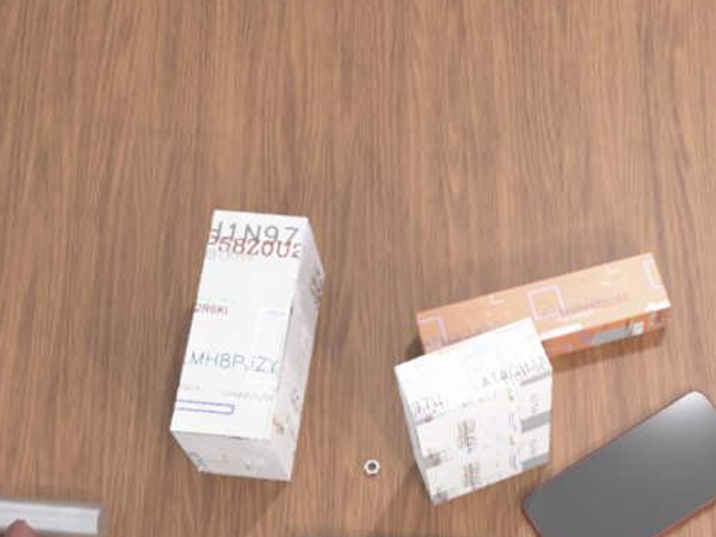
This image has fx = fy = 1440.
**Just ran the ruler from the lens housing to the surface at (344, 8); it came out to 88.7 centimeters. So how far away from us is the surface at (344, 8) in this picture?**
88.7 centimeters

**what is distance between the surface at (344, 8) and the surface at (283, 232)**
Approximately 20.1 centimeters

